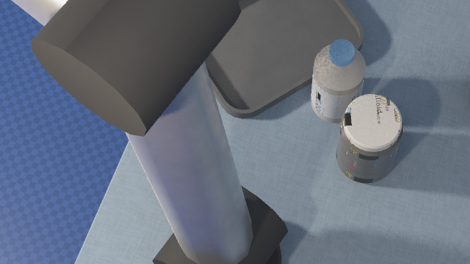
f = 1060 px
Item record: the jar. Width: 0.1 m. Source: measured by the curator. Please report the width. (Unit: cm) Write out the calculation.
Physical size = 10.0 cm (given)
So the width is 10.0 cm.
